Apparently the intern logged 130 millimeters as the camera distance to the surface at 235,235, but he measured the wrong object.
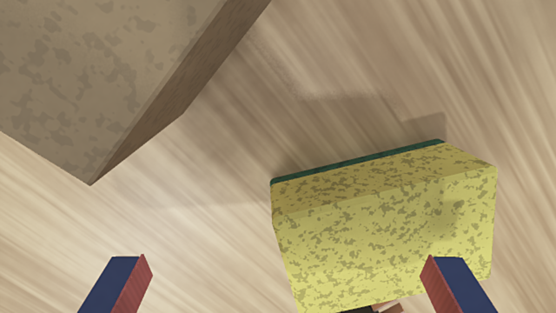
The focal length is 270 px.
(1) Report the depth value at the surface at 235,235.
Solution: 161 millimeters.
